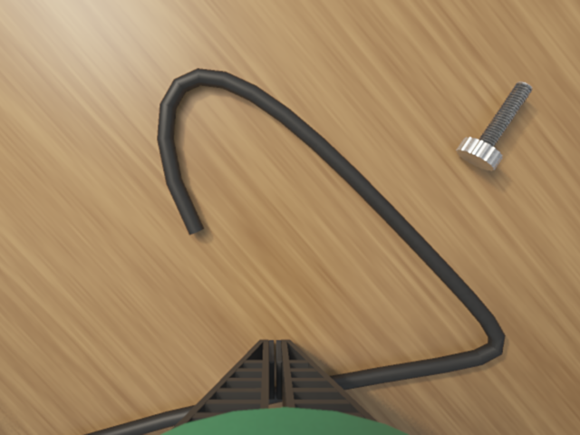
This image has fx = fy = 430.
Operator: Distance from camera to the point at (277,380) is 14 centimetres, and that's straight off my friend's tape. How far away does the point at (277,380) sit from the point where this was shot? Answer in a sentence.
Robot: The camera is 14 centimetres from the point at (277,380).
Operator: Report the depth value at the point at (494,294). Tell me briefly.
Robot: 16.1 centimetres from the camera.
